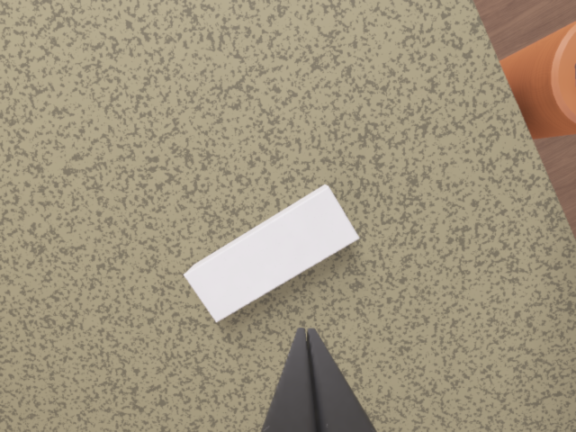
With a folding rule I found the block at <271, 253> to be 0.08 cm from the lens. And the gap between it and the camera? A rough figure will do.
Roughly 25 cm. The 0.08 cm figure must have the wrong number or unit.
